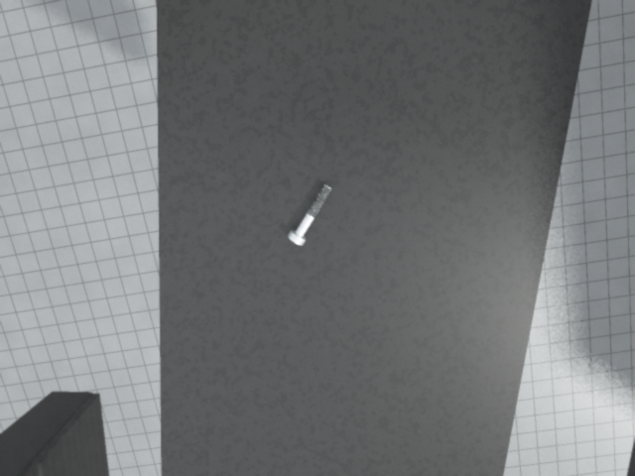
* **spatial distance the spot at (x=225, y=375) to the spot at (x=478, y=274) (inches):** 7.4
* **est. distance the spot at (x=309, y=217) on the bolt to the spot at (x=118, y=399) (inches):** 7.7
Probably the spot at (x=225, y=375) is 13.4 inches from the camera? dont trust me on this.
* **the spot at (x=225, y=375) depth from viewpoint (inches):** 12.5
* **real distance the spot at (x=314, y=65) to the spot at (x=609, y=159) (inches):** 7.5
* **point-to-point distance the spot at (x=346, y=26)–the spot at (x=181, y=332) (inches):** 8.9
